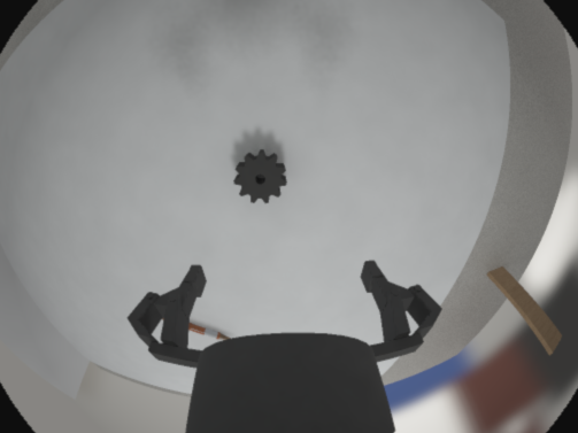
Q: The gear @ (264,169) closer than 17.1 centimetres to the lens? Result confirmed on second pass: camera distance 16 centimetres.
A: Yes.
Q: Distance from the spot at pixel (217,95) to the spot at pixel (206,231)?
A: 13 centimetres.
